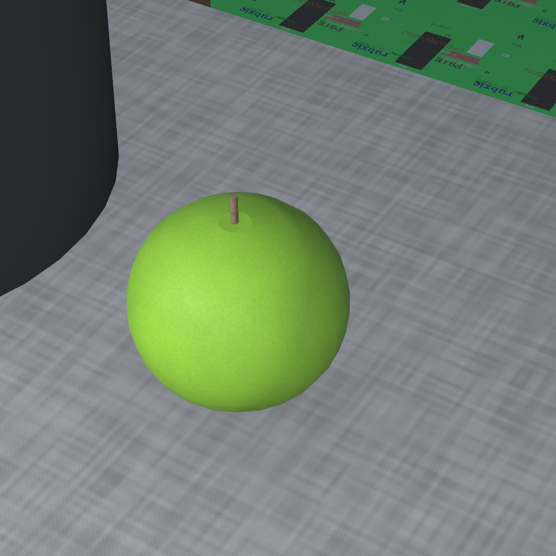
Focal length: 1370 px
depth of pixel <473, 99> 584 millimetres
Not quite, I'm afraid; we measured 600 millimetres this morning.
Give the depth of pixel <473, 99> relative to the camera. 600 millimetres
